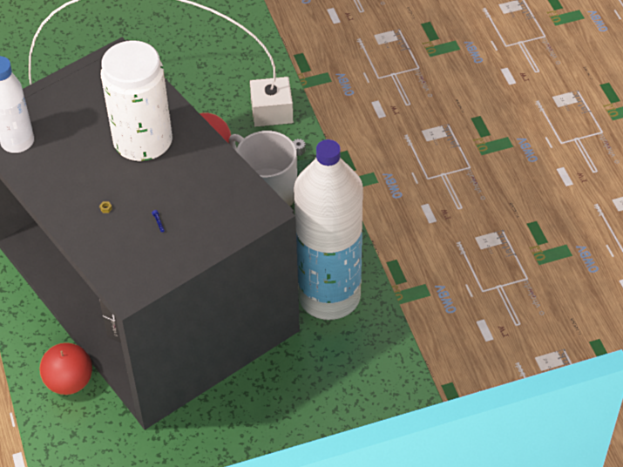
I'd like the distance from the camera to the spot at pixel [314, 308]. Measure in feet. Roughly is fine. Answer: Roughly 7 ft
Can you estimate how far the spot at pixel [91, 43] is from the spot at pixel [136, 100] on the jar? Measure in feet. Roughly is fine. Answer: Roughly 2 ft
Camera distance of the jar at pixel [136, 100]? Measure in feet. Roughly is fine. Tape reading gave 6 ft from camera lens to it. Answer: 6 ft
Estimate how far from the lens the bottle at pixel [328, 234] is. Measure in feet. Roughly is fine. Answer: Roughly 6 ft
